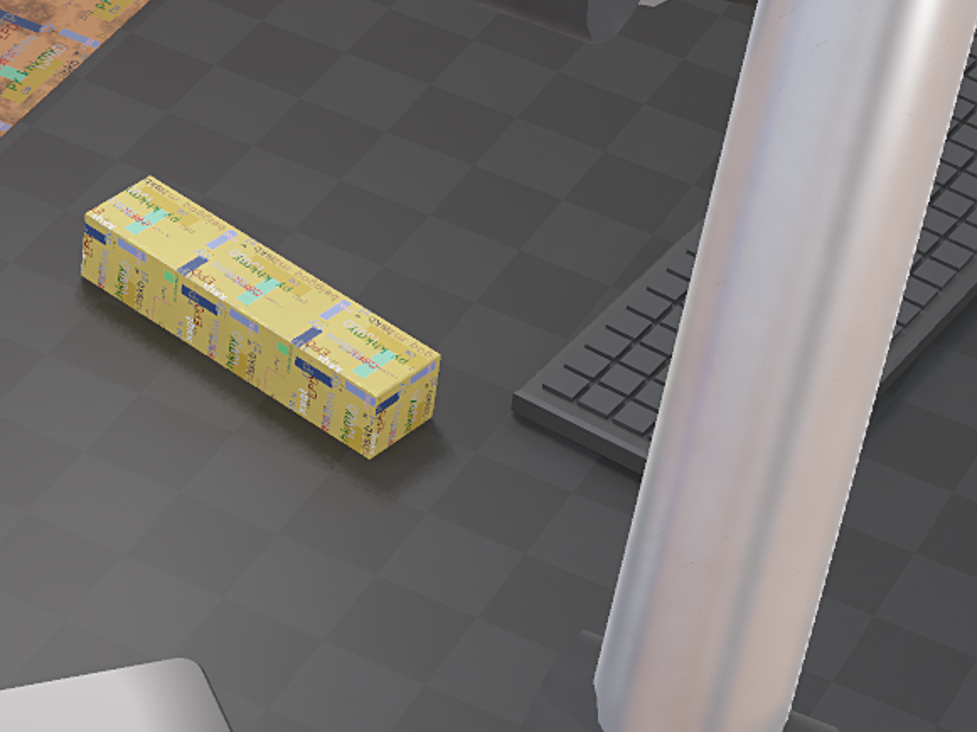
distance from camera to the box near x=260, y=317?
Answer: 1.81 meters.
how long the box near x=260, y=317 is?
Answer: 0.19 meters.
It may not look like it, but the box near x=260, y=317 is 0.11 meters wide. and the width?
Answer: 0.11 meters.
